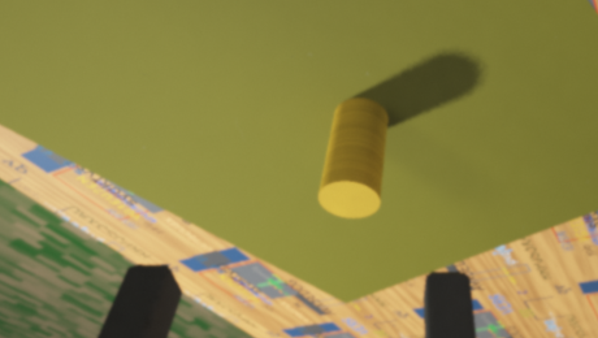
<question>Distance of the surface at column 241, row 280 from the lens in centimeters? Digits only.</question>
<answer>49.6</answer>
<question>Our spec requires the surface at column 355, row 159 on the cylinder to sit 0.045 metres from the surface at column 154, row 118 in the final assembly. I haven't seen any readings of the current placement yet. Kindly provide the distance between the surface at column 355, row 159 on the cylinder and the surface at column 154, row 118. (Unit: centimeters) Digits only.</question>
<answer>14.2</answer>
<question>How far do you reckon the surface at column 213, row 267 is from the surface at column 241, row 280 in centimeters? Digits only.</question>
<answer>2.9</answer>
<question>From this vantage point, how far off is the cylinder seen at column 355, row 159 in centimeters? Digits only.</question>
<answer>26.3</answer>
